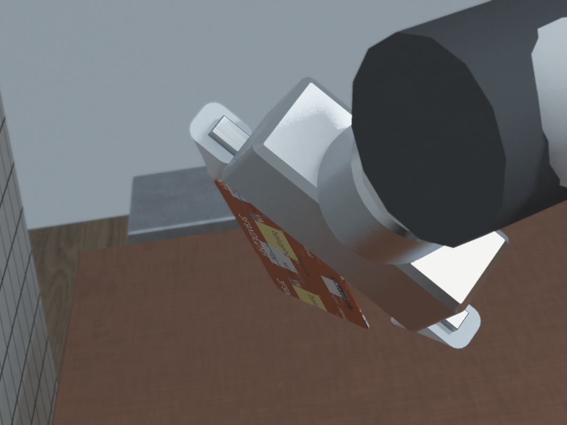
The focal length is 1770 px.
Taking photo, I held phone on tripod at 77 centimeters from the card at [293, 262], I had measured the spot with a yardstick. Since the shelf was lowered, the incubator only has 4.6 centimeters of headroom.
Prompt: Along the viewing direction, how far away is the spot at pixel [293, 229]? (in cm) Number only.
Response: 68.3

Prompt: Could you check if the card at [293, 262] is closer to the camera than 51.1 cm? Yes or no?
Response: No

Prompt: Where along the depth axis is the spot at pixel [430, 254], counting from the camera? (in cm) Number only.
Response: 65.1

